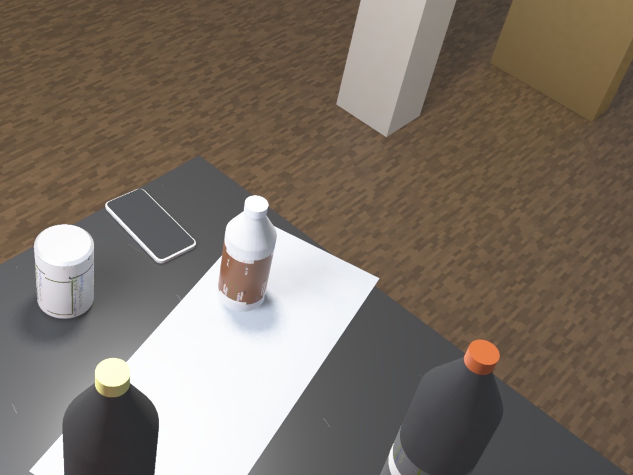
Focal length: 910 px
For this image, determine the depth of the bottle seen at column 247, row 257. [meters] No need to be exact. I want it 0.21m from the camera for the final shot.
1.18
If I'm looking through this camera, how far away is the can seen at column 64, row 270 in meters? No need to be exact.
1.13
